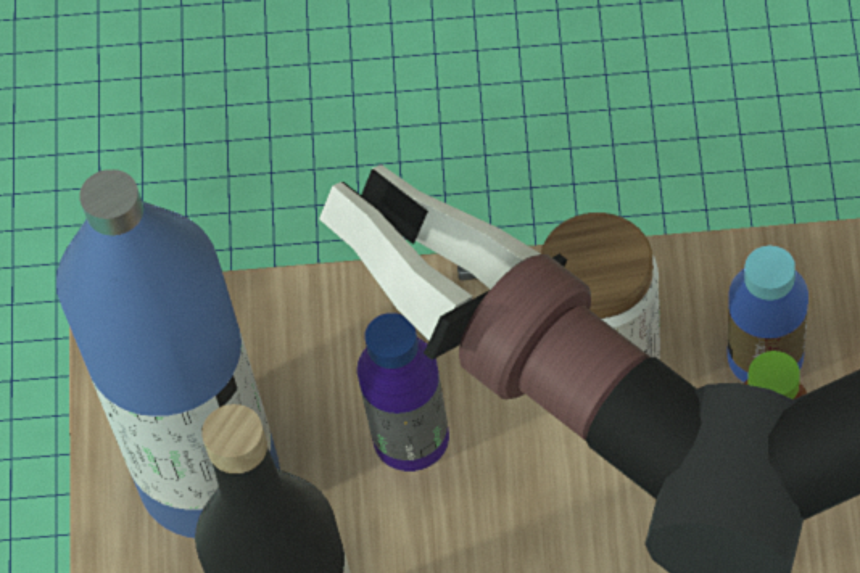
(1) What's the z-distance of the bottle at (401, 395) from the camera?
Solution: Looks like 1.57 m.
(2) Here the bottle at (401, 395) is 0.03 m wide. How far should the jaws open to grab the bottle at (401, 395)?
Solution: 0.03 m wide.
